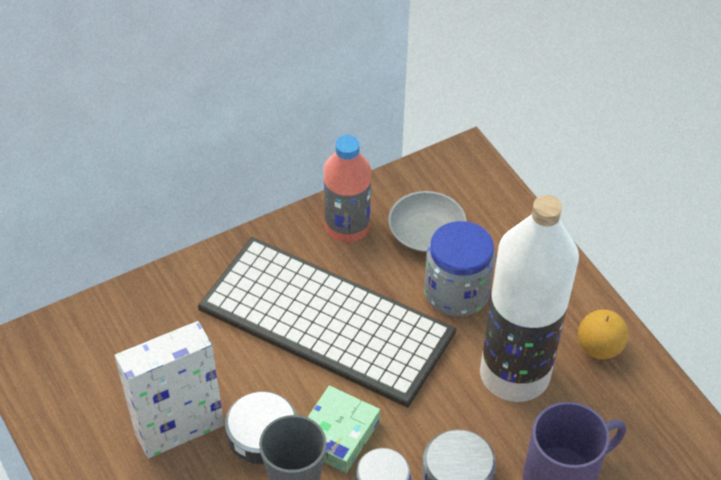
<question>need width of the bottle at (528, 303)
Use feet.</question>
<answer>0.3 ft</answer>
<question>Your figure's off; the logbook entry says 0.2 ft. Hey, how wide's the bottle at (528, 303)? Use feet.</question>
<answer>0.2 ft</answer>
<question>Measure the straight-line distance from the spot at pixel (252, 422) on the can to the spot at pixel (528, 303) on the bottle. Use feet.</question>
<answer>0.8 ft</answer>
